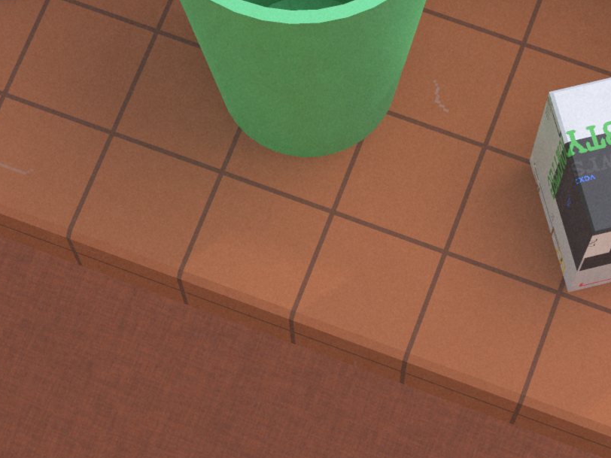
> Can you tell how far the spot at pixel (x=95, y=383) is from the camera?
Its depth is about 138.5 cm.
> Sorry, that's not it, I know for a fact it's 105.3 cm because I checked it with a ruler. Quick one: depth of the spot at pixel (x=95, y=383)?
It's 105.3 cm, as stated.
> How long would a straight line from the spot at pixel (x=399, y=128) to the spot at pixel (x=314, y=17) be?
8.8 cm
